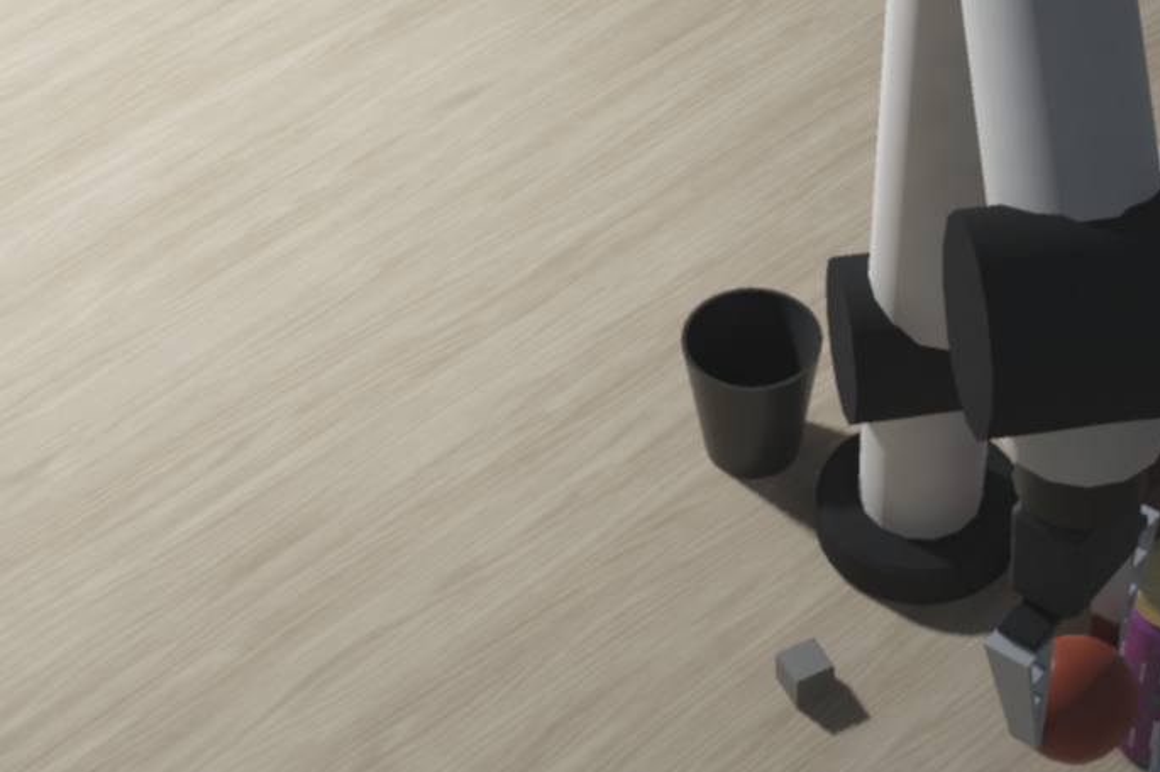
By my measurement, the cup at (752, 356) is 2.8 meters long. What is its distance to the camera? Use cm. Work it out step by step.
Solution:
2.8 meters can't be right, so I'll go by the picture.
True size ≈ 12.2 cm
Edges: (751, 288), (751, 478)
Size in pixels = 478 - 288 = 190 px
Focal length ≈ 2850 px
Depth = focal length · true size / size in pixels = 2850 · 12.2 / 190 = 183.0 cm
